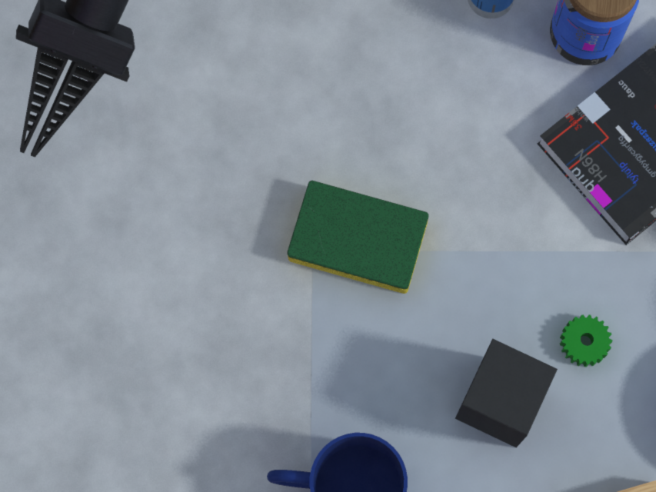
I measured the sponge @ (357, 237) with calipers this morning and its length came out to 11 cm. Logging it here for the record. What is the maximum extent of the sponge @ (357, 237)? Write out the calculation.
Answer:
Real size = 11.0 cm (from the question)
Answer: 11.0 cm
